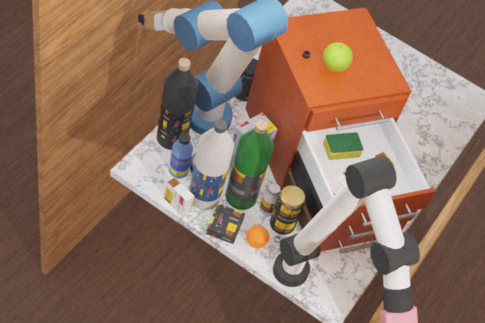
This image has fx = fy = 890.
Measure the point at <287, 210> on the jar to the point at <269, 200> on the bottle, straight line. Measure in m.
0.09 m.

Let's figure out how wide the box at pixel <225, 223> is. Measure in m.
0.08 m.

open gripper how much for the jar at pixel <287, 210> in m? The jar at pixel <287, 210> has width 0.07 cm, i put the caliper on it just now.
That 0.07 cm doesn't fit this picture. I'd estimate 0.07 m.

